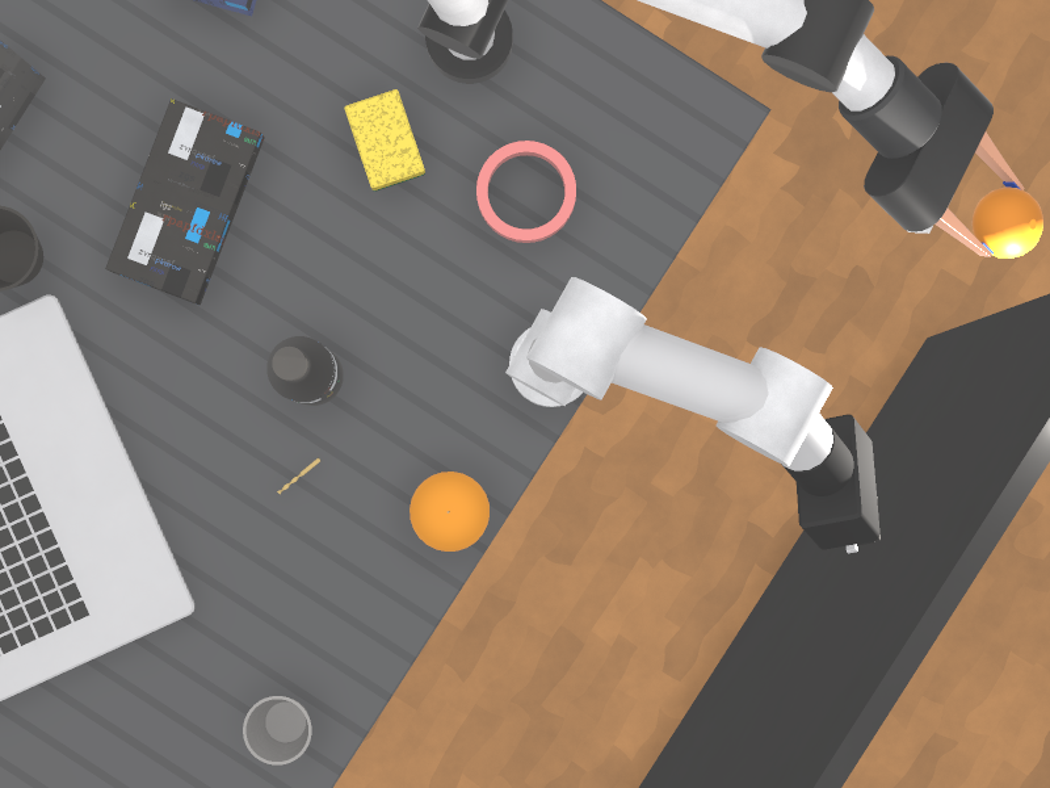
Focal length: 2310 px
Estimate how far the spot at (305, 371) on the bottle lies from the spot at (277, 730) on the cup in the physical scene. 41 cm
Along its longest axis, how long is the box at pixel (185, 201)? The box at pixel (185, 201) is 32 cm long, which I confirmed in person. 32 cm end to end.
